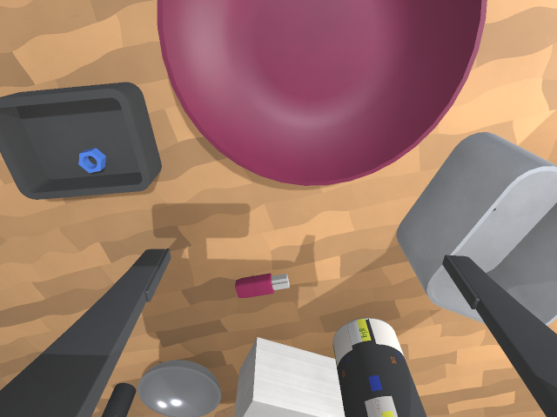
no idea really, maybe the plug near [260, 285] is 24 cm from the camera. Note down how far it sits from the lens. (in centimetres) 31.5
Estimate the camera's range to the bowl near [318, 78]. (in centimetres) 24
